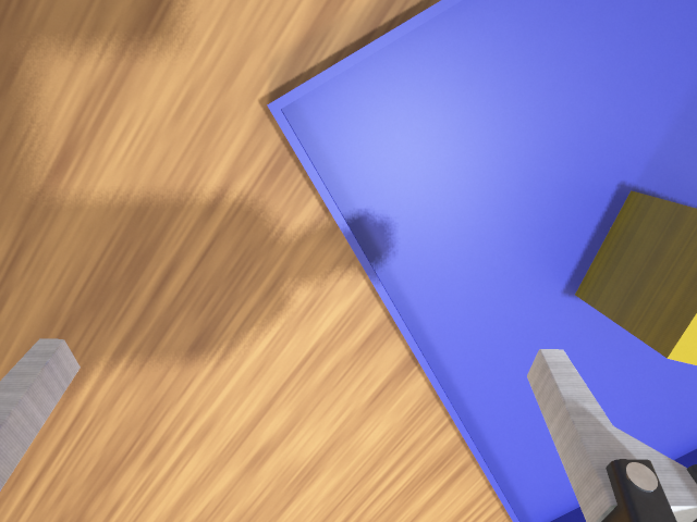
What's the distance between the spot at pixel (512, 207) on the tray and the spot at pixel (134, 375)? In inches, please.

They're about 7.5 in apart.

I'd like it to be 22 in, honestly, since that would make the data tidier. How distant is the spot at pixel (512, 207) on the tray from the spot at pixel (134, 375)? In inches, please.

Roughly 7.5 in in a straight line.

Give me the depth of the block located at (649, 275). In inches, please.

Around 6.7 in.

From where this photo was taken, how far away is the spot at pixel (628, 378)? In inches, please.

Depth: 9.2 in.

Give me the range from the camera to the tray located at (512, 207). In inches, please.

I'd say 7.3 in.

